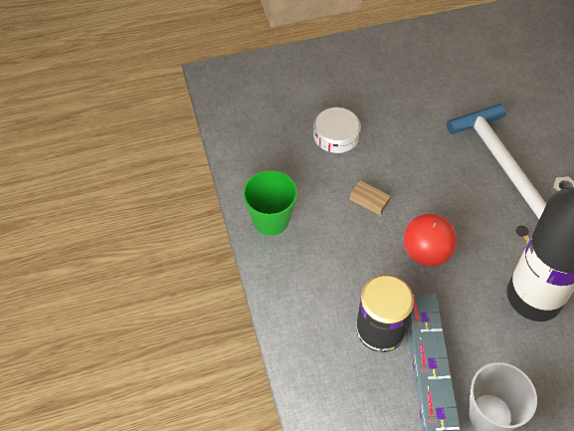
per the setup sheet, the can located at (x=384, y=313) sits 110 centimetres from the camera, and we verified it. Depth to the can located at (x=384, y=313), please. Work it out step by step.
Depth = 110.0 cm (your figure)
Answer: 110.0 cm
